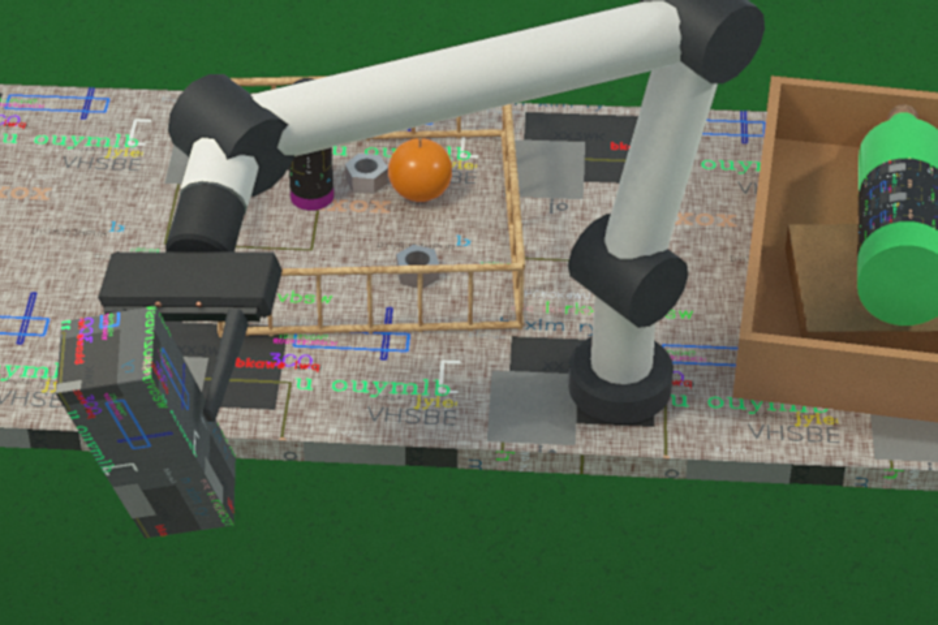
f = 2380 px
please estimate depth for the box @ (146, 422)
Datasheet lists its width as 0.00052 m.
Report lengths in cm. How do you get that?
0.00052 m can't be right, so I'll go by the picture.
Real size ≈ 9.6 cm
Endpoints: (93, 452), (202, 394)
Size in the image = √((202 - 93)² + (452 - 394)²) = 123 px
Depth = focal length × real size / size in the image = 2380 × 9.6 / 123 = 185.8 cm
